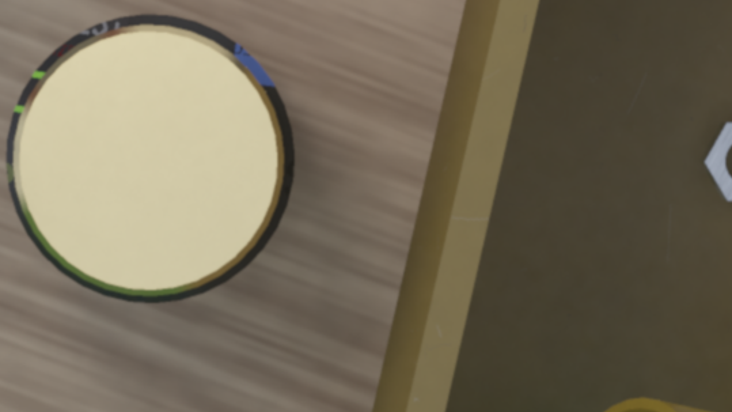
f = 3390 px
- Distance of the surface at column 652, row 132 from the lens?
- About 114 centimetres
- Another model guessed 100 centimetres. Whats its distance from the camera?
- About 114 centimetres
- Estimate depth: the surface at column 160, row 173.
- About 101 centimetres
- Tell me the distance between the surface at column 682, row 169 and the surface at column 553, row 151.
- About 4 centimetres
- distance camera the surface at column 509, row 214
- About 114 centimetres
